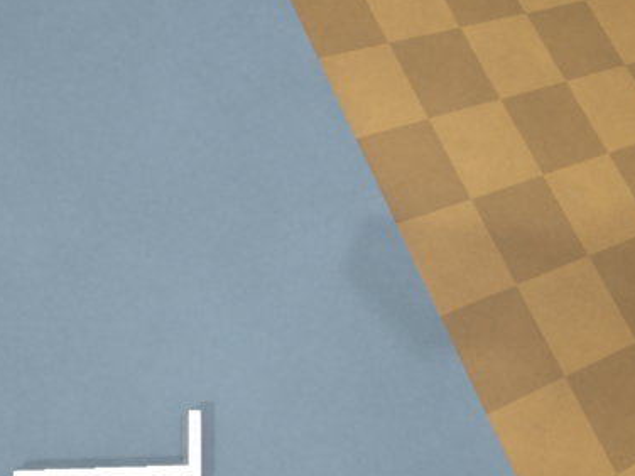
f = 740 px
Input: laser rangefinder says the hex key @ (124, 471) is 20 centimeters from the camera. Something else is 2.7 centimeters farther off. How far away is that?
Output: 22.7 centimeters
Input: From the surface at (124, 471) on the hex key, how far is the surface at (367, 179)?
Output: roughly 12.8 centimeters
